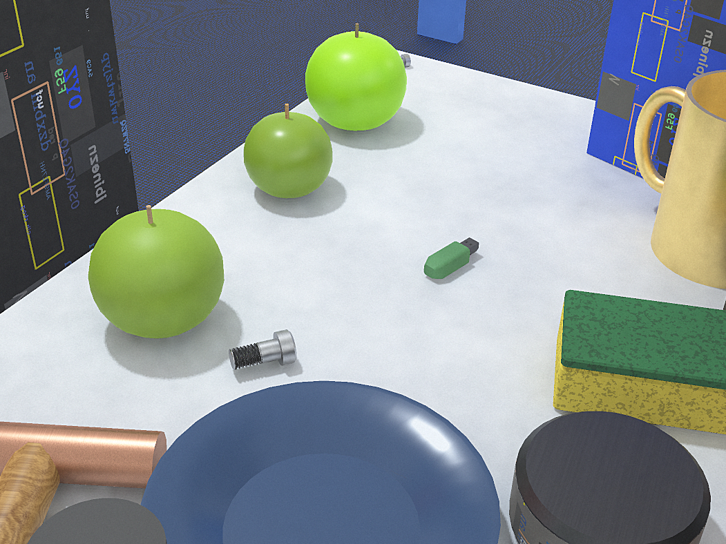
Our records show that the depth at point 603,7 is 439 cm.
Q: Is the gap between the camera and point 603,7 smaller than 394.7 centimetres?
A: No
